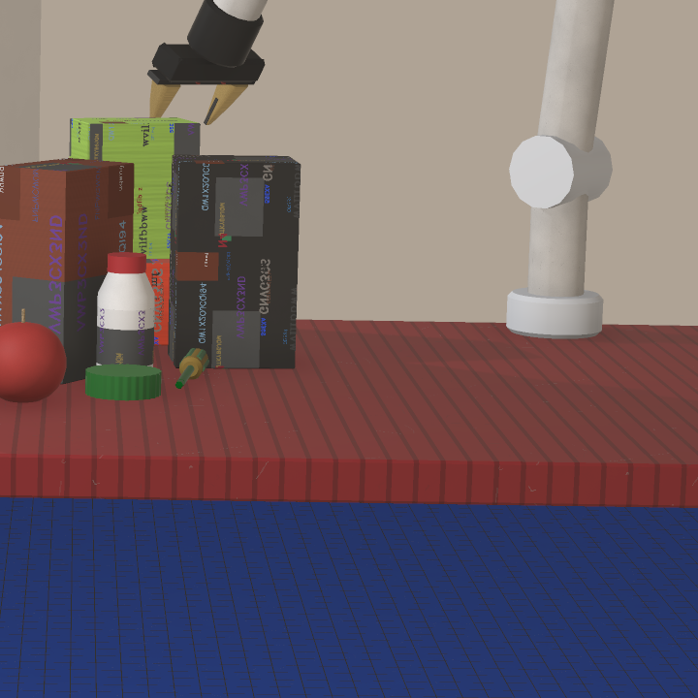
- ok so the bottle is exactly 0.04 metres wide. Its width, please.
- 0.04 metres
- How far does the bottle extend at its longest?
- 0.08 metres
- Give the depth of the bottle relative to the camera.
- 1.87 metres
